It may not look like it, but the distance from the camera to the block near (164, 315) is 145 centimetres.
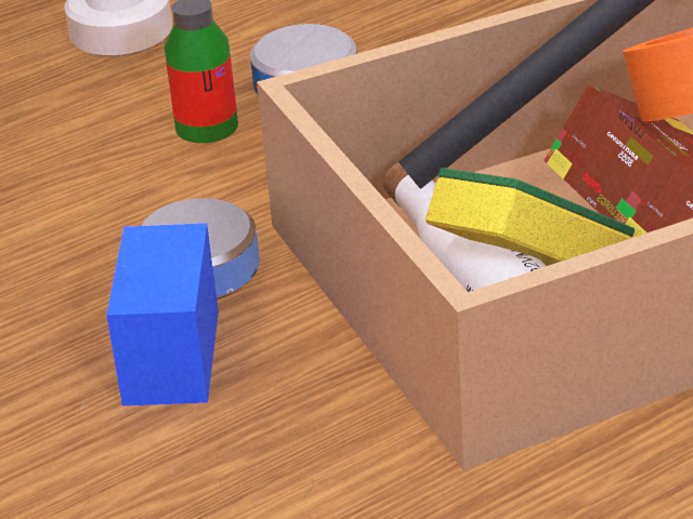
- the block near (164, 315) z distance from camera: 145 centimetres
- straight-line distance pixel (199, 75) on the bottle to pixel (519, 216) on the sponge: 45 centimetres
